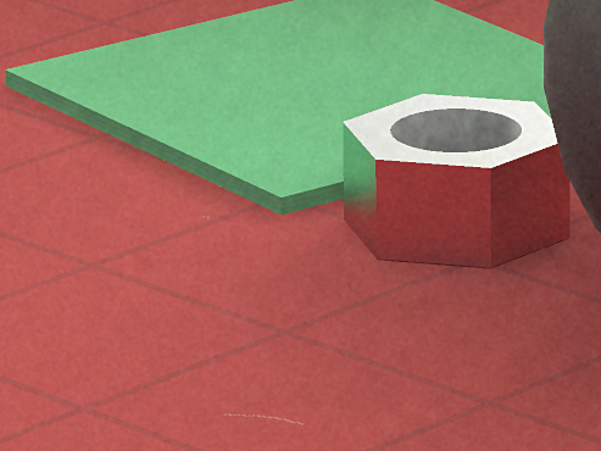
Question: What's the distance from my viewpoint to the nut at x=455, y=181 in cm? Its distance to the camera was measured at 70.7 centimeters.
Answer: 70.7 centimeters

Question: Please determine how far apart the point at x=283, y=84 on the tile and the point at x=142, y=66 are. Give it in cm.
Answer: about 1.9 centimeters

